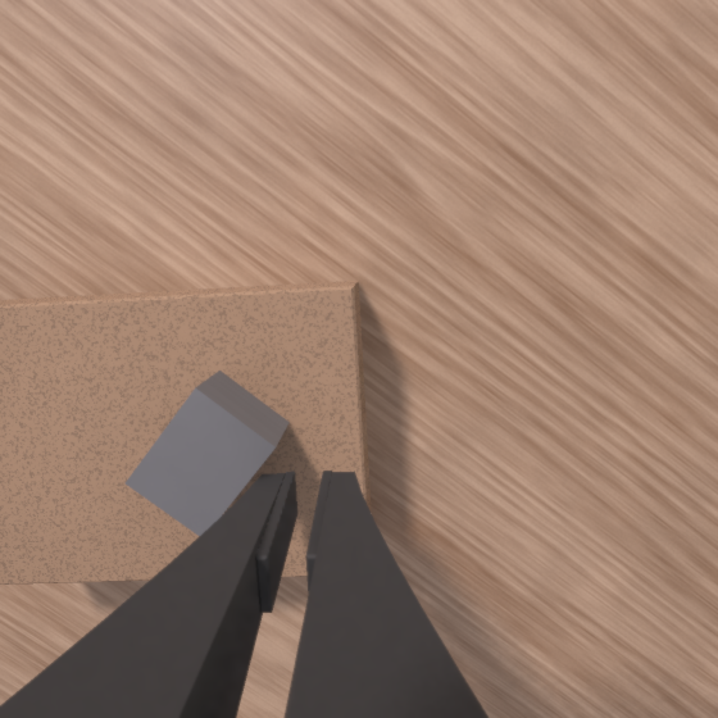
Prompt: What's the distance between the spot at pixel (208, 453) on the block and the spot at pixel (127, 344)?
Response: approx. 1.6 inches

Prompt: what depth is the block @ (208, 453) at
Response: approx. 5.1 inches

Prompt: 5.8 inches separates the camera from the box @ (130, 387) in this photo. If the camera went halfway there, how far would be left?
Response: 2.9 inches

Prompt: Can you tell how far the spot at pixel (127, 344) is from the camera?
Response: approx. 5.7 inches

